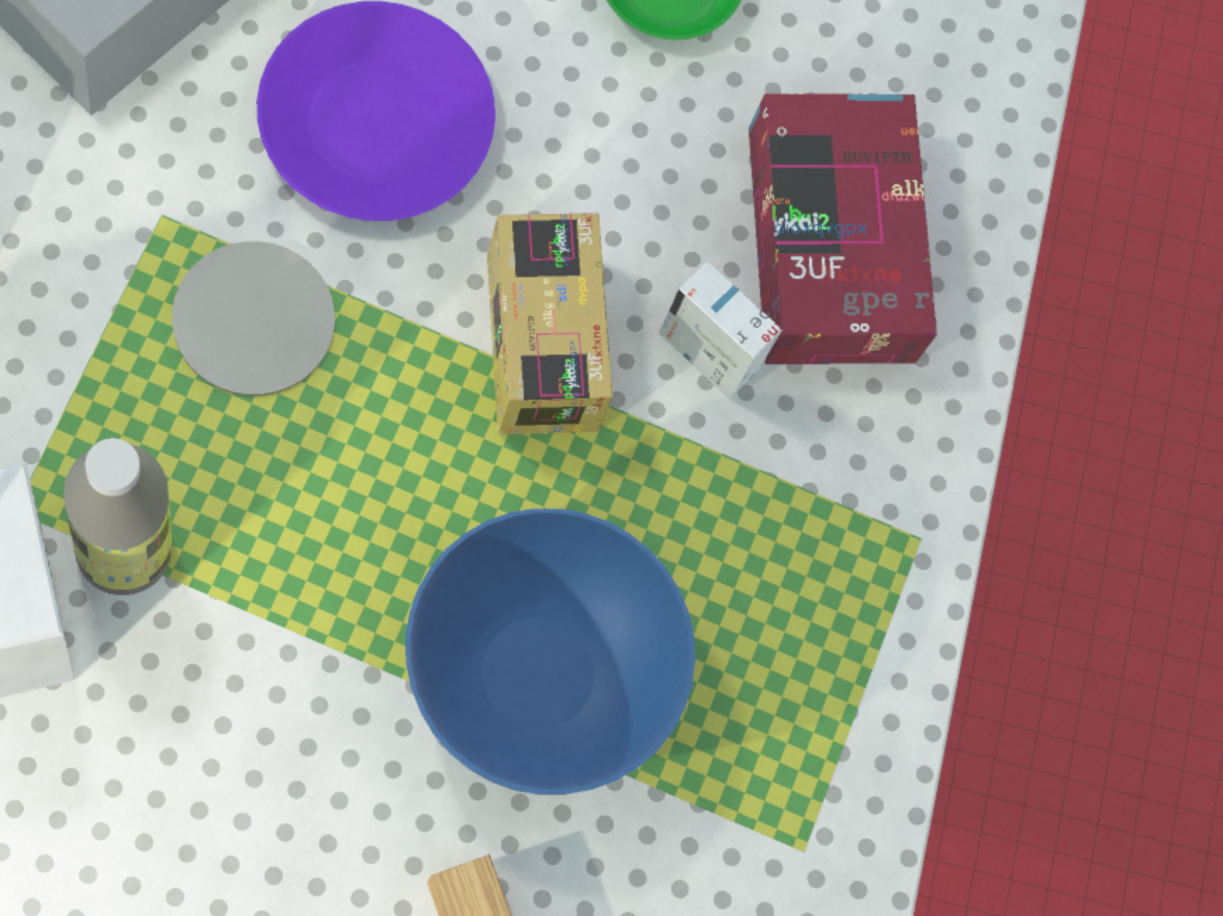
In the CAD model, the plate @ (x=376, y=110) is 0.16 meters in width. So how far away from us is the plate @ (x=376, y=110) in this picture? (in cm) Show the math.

True size = 16.0 cm (from the question)
Opposite edges: (256, 111), (494, 111)
Size in pixels = 494 - 256 = 238 px
Focal length ≈ 2760 px
Distance = focal length * true size / size in pixels = 2760 * 16.0 / 238 = 185.5 cm
